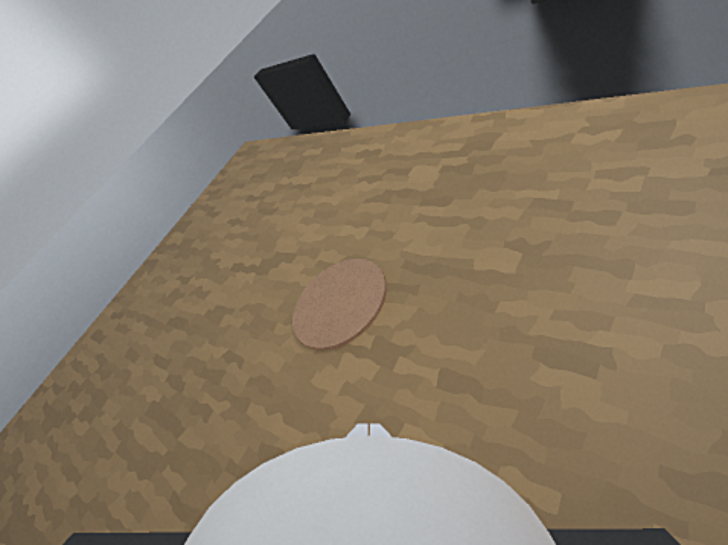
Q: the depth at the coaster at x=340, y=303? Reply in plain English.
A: The coaster at x=340, y=303 is at a depth of 40.4 centimetres.
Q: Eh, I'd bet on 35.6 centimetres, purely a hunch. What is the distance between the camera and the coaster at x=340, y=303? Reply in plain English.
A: The camera sees the coaster at x=340, y=303 at a depth of 40.4 centimetres.
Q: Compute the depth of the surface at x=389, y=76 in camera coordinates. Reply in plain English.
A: The distance between the lens and the surface at x=389, y=76 is 268.9 centimetres.
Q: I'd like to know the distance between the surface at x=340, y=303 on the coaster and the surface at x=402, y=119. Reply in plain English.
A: Going straight from the surface at x=340, y=303 on the coaster to the surface at x=402, y=119 covers 206.6 centimetres.
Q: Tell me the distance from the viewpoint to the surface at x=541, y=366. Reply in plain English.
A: Relative to the camera, the surface at x=541, y=366 sits at a depth of 28.3 centimetres.
